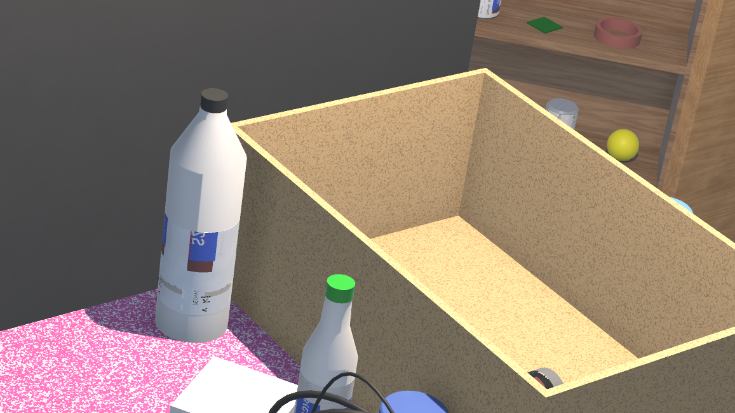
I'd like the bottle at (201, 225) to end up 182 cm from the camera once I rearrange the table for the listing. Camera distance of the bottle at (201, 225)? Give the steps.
Physical size ~ 8.7 cm
Edges: (164, 212), (240, 218)
Size in the image = sqrt((240 - 164)**2 + (218 - 212)**2) = 76 px
Focal length ~ 2000 px
Depth = focal length * physical size / size in the image = 2000 * 8.7 / 76 = 228.9 cm
